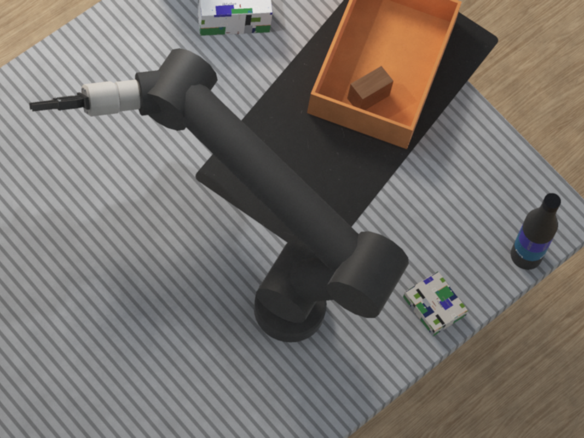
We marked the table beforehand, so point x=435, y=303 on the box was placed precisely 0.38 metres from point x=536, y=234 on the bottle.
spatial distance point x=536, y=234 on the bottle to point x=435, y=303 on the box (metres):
0.38
